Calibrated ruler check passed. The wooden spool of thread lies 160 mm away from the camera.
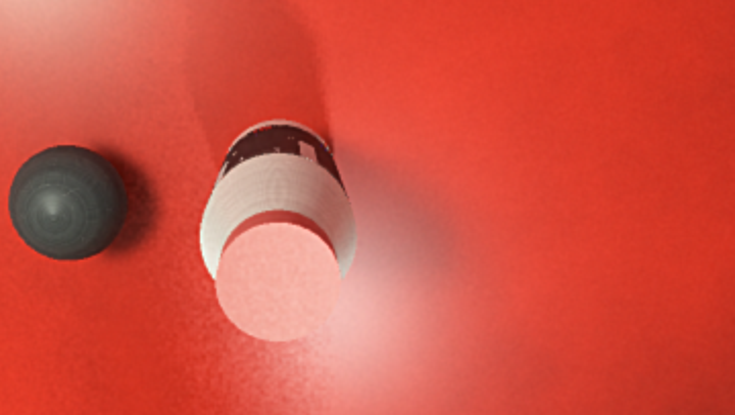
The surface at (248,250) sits 189 mm from the camera.
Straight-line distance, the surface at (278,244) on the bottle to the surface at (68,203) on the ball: 115 mm.
